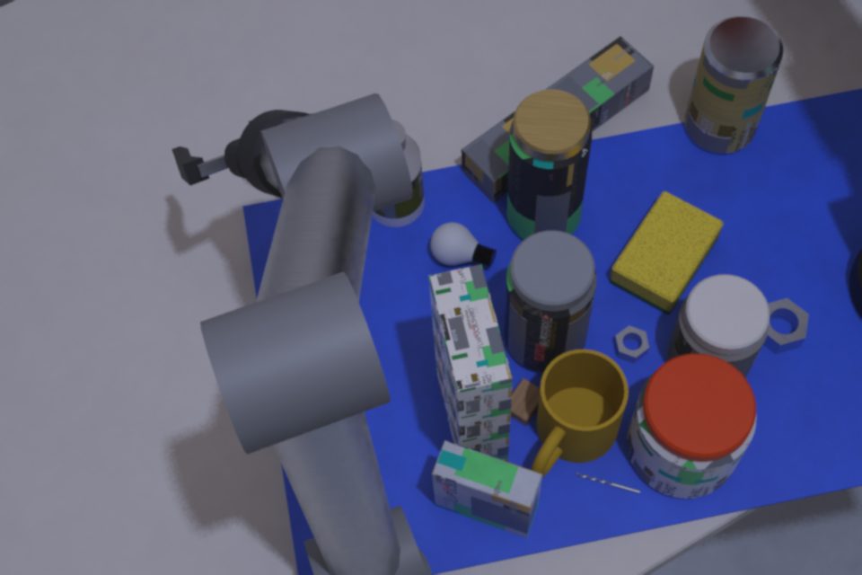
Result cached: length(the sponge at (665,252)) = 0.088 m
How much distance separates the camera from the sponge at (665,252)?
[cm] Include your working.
True span = 8.8 cm, as given
Endpoints: (636, 297), (694, 206)
Span in pixels = sqrt((694 - 636)^2 + (297 - 206)^2) = 108 px
Focal length ≈ 1230 px
Distance = focal length * true span / span in pixels = 1230 * 8.8 / 108 = 100.2 cm
